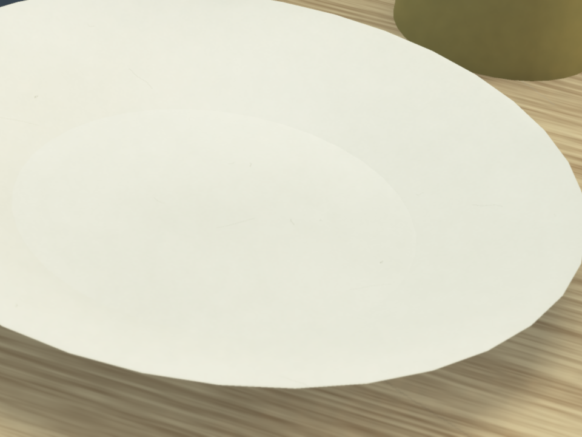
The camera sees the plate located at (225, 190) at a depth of 0.41m.
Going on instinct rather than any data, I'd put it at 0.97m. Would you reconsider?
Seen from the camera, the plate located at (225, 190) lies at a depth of 0.41m.
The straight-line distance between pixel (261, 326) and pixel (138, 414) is 0.036m.
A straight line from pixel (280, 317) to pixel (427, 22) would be 0.144m long.
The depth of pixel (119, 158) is 0.415m.
